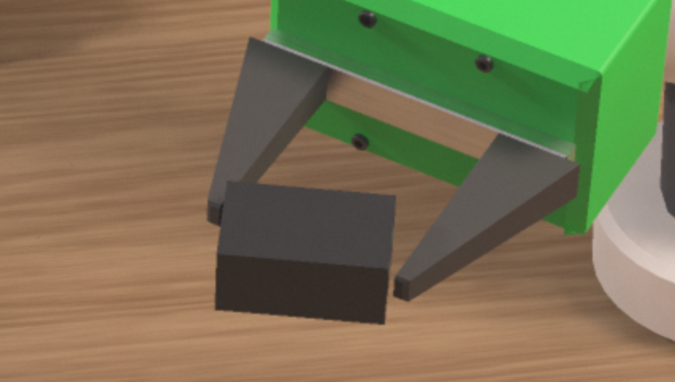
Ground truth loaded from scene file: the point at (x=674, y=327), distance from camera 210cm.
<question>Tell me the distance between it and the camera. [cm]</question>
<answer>210 cm</answer>
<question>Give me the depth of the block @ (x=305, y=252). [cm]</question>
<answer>140.1 cm</answer>
